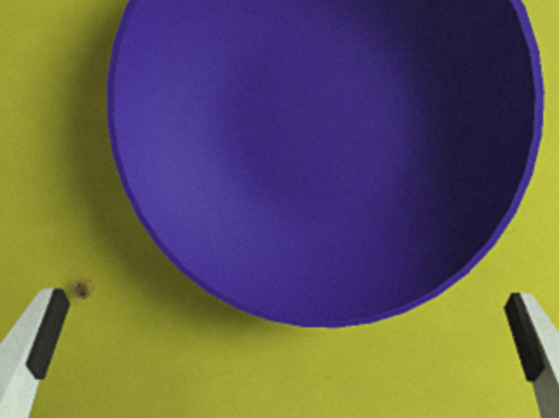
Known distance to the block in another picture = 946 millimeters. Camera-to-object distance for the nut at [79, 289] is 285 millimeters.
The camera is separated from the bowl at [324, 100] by 232 millimeters.
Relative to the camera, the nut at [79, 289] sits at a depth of 285 millimeters.
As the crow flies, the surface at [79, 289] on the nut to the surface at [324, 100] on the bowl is 163 millimeters.
